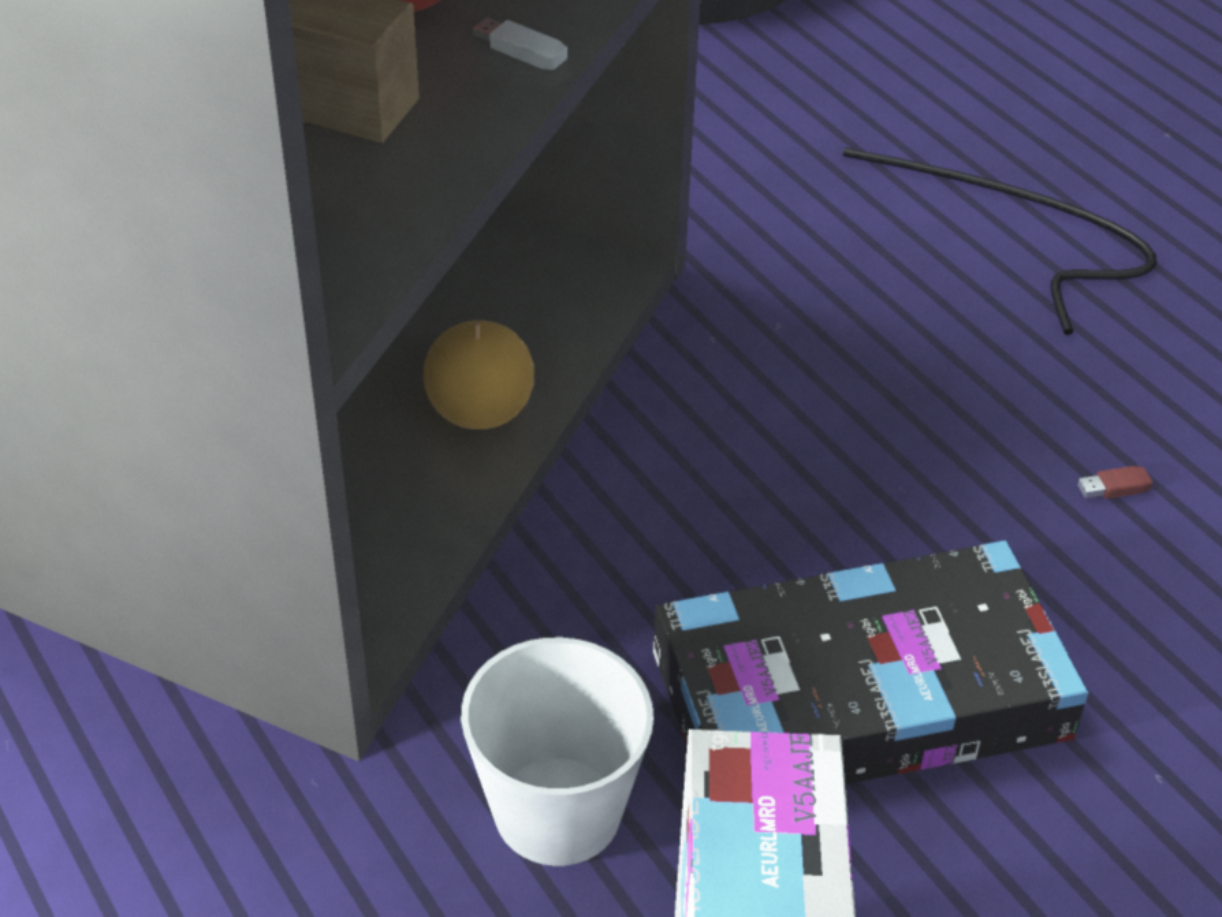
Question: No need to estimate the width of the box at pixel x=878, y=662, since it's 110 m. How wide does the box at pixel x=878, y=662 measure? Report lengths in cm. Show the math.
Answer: 110 m can't be right, so I'll go by the picture.
Depth ≈ 98.0 cm
Edge pixels: (851, 568), (889, 775)
Size in the image = √((889 - 851)² + (775 - 568)²) = 210 px
Focal length ≈ 1970 px
True size = depth × size in the image / focal length = 98.0 × 210 / 1970 = 10.4 cm
